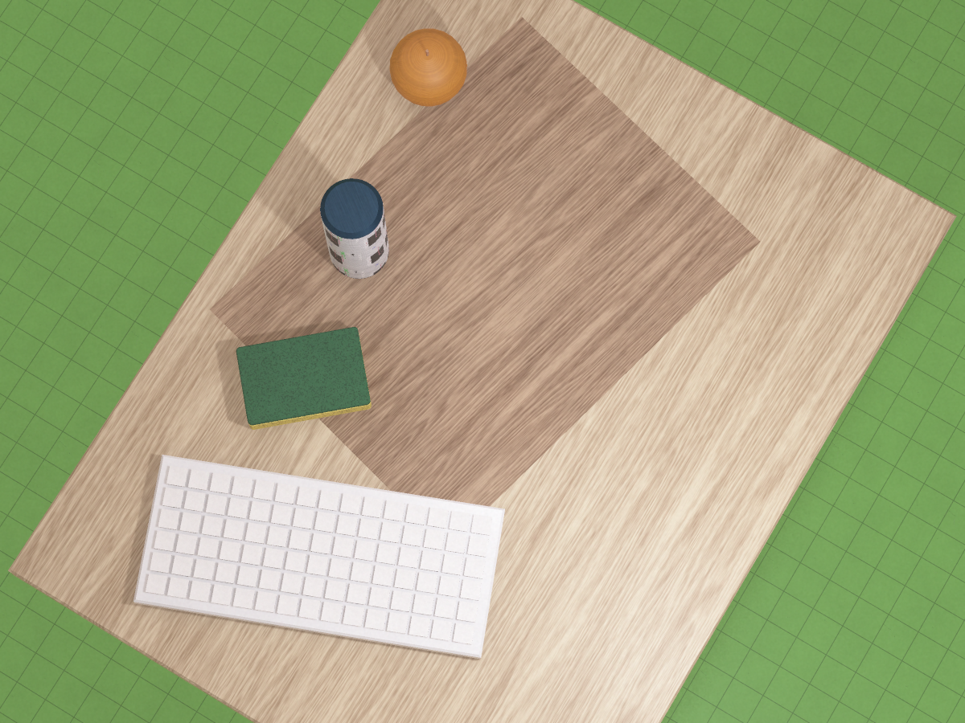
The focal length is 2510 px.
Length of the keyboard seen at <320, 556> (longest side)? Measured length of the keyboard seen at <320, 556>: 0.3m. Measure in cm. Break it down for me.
Physical size ~ 30.0 cm (as stated)
No estimate is needed, so the answer is 30.0 cm.
